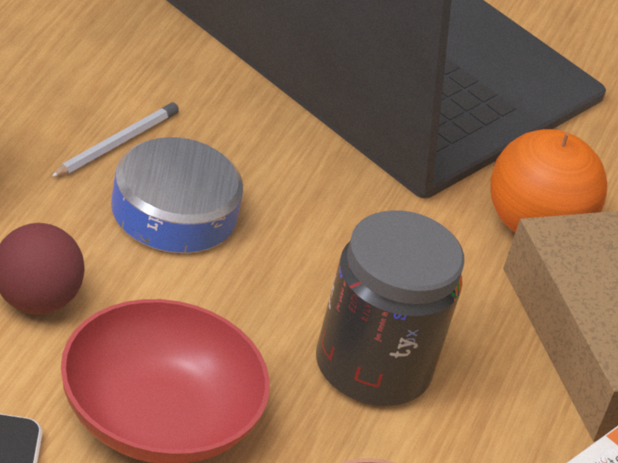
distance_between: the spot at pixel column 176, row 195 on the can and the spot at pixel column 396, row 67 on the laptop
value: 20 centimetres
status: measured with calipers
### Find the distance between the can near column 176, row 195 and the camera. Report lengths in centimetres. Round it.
154 centimetres.

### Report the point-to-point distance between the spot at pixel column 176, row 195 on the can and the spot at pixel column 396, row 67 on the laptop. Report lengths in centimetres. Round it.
20 centimetres.

